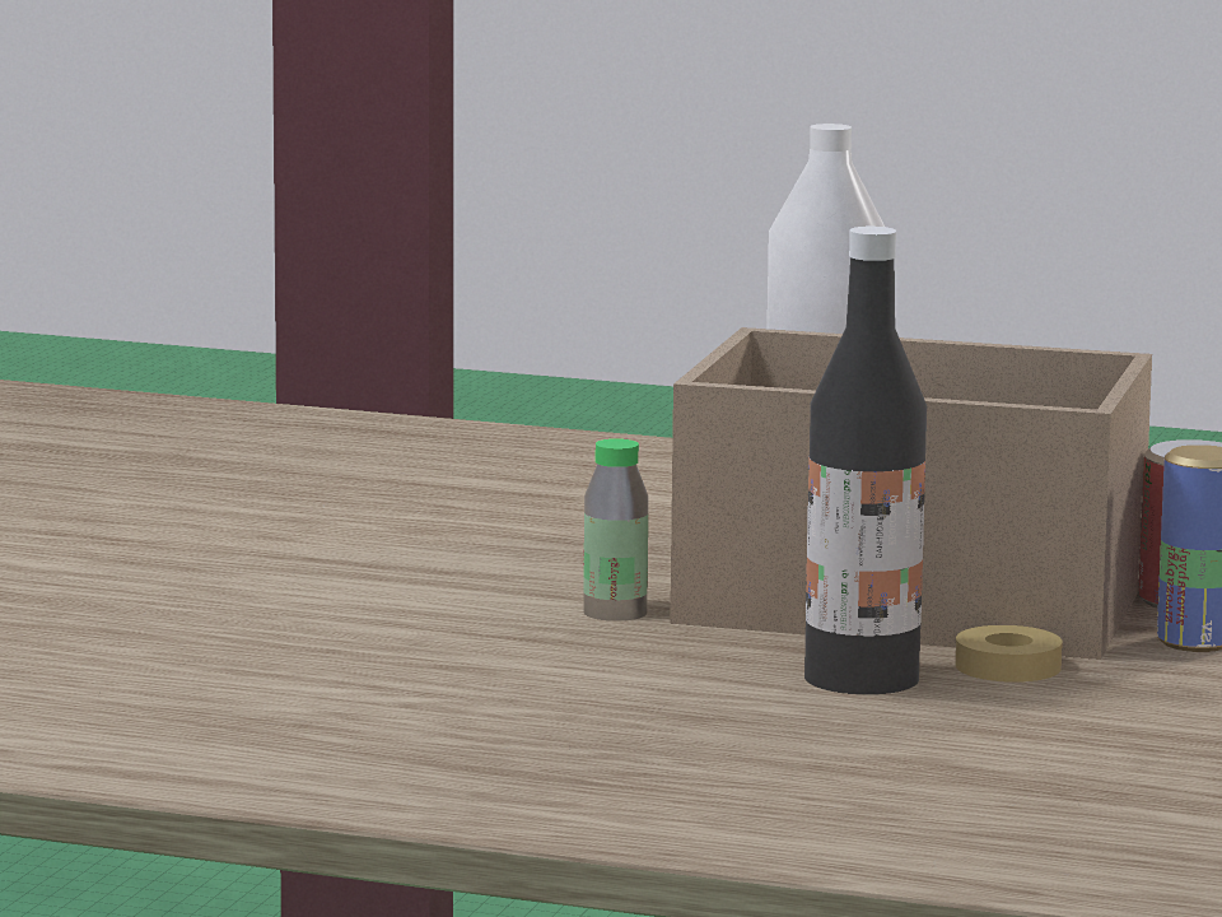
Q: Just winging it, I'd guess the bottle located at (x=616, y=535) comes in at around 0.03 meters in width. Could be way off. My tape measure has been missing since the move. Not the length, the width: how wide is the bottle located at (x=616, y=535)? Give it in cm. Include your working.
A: Distance from the camera: about 283.7 cm
Edge pixels: (585, 529), (647, 530)
Apparent size = sqrt((647 - 585)^2 + (530 - 529)^2) = 62 px
Focal length: about 4100 px
True size = distance from the camera * apparent size / focal length = 283.7 * 62 / 4100 = 4.3 cm
